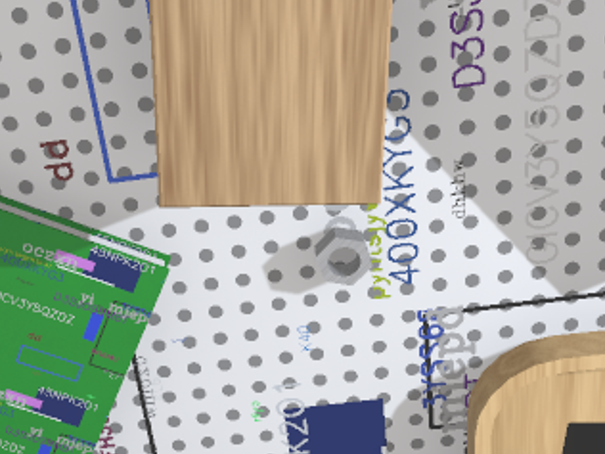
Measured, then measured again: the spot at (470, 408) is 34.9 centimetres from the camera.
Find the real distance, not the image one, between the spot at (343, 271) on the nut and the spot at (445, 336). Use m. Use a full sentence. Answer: A string stretched from the spot at (343, 271) on the nut to the spot at (445, 336) would measure 0.041m.
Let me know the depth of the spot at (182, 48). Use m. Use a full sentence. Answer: The distance from the camera to the spot at (182, 48) is 0.244m.
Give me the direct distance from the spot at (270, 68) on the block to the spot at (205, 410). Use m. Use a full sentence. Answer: Measured point to point, the spot at (270, 68) on the block and the spot at (205, 410) are 0.139m apart.
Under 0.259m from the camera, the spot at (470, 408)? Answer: no
